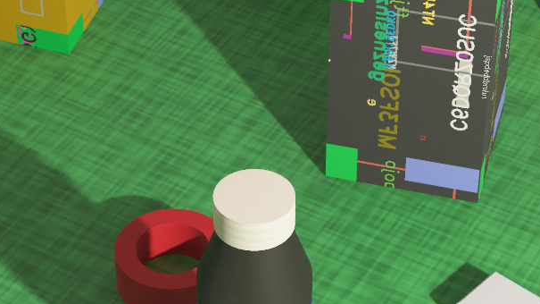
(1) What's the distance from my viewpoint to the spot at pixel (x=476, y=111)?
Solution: Estimated at 860mm.
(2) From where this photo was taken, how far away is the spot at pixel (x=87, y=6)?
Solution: Approximately 990mm.
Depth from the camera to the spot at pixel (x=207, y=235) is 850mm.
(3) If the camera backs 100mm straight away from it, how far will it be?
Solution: Going by the figure you gave, it's 950mm.
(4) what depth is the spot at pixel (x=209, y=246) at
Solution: That's 724mm.
